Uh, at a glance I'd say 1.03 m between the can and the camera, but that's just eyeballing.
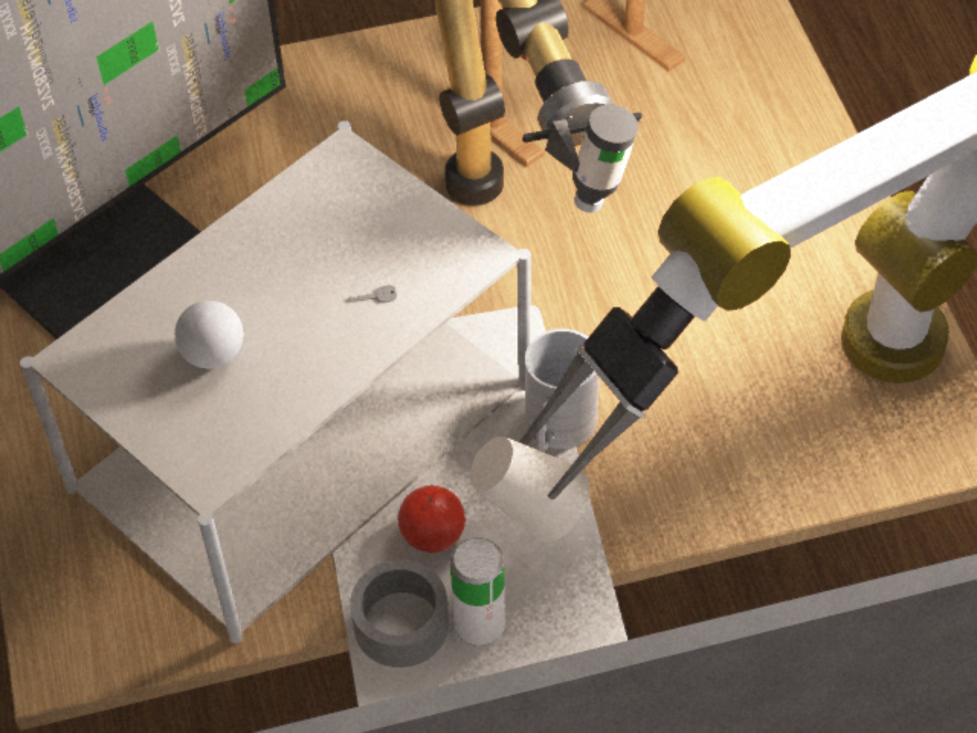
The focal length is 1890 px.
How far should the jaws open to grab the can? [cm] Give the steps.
Distance ≈ 186.3 cm
Endpoints: (453, 592), (505, 590)
Size in the image = √((505 − 453)² + (592 − 590)²) = 52 px
Physical size = distance × size in the image ÷ focal length = 186.3 × 52 ÷ 1890 = 5.1 cm
